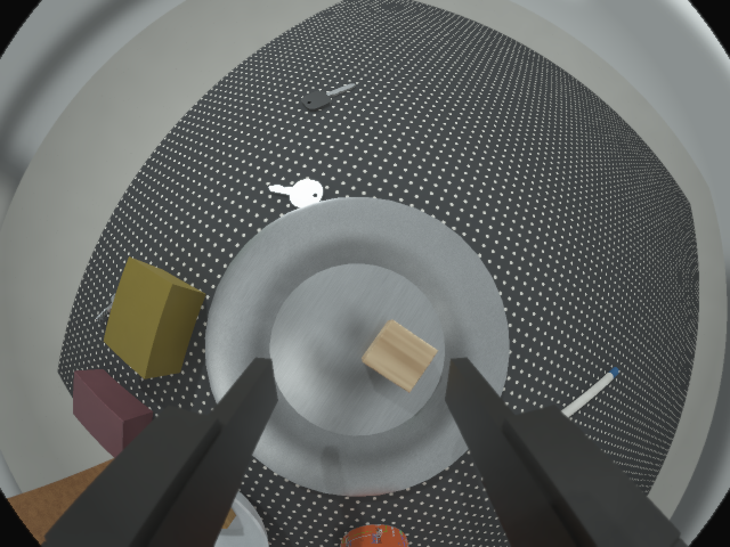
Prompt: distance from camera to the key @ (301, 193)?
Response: The key @ (301, 193) sits 18.8 centimeters from the camera.

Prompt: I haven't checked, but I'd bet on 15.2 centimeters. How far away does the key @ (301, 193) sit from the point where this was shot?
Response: Seen from the camera, the key @ (301, 193) lies at a depth of 18.8 centimeters.

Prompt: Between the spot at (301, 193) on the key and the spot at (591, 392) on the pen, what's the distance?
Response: The segment joining the spot at (301, 193) on the key and the spot at (591, 392) on the pen has a length of 30.1 centimeters.

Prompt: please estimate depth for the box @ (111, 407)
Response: The z-distance from the camera to the box @ (111, 407) is 11.4 centimeters.

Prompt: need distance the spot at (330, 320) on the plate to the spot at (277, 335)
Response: From the spot at (330, 320) on the plate to the spot at (277, 335) it is 3.7 centimeters.

